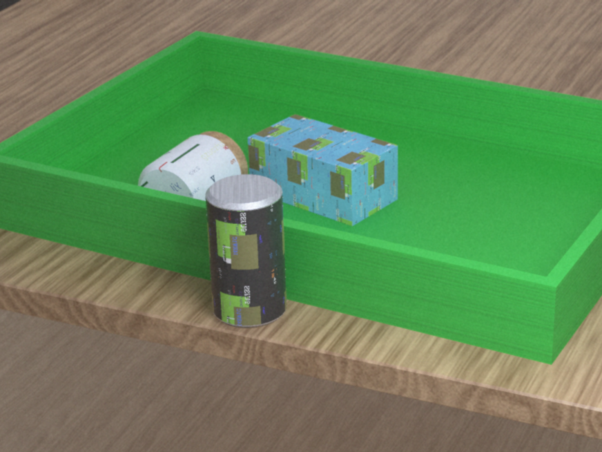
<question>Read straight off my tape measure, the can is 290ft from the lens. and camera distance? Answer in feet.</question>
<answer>290ft can't be right. It looks like about 4ft.</answer>
